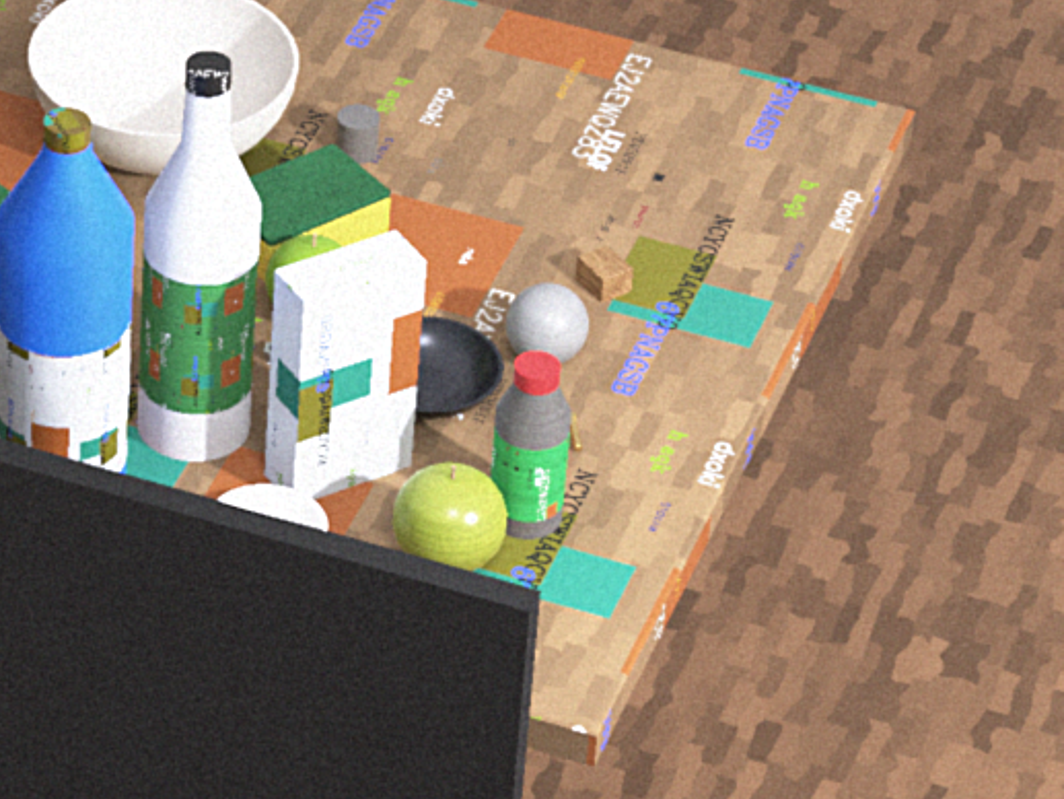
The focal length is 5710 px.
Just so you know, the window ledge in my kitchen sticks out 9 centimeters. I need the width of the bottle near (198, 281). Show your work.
Depth ≈ 374.9 cm
Endpoints: (145, 253), (256, 257)
Apparent size = sqrt((256 - 145)^2 + (257 - 253)^2) = 111 px
Physical size = depth * apparent size / focal length = 374.9 * 111 / 5710 = 7.3 cm
